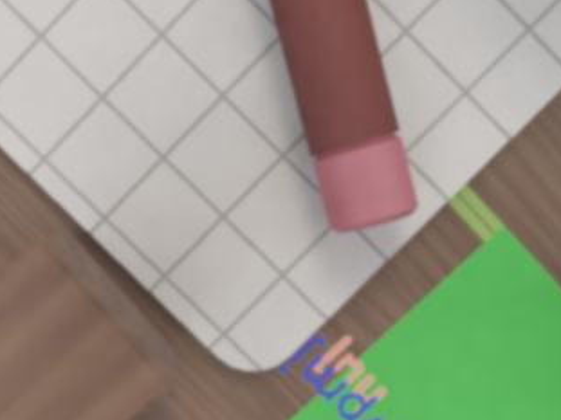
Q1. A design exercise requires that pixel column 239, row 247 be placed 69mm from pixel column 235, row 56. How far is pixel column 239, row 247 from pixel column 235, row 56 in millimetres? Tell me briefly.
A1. Estimated: 31mm.

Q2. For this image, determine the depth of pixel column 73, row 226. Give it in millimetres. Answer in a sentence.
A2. I'd estimate 120mm.

